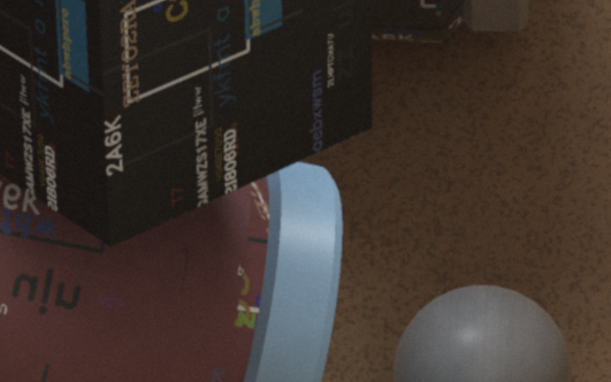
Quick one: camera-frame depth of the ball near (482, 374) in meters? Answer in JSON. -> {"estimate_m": 0.85}
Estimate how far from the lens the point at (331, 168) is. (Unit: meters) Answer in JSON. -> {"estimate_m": 0.921}
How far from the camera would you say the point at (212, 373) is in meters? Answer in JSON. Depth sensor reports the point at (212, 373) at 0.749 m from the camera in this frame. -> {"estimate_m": 0.749}
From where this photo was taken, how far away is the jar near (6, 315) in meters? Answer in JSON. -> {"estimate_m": 0.741}
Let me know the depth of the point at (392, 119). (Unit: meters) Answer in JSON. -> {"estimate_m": 0.927}
